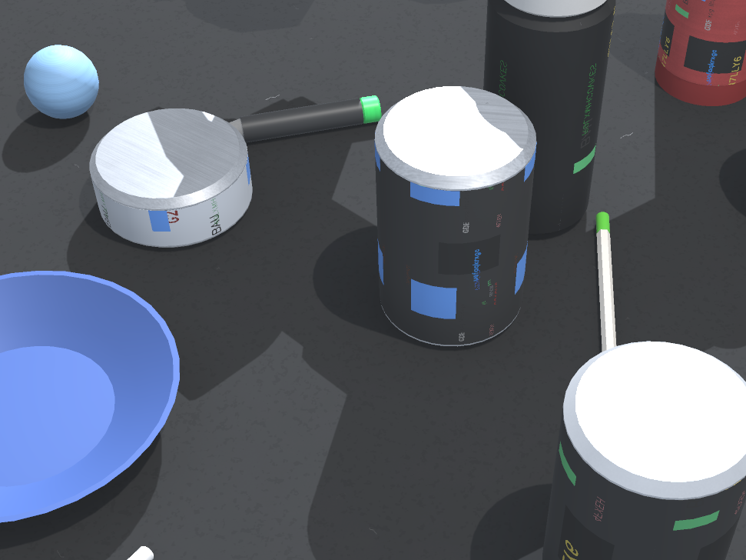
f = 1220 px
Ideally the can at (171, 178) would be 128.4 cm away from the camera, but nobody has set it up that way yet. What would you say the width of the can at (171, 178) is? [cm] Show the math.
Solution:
Distance from the camera ≈ 65.1 cm
Opposite edges: (94, 189), (249, 166)
Size in the image = √((249 − 94)² + (189 − 166)²) = 157 px
Actual size = distance from the camera × size in the image ÷ focal length = 65.1 × 157 ÷ 1220 = 8.4 cm
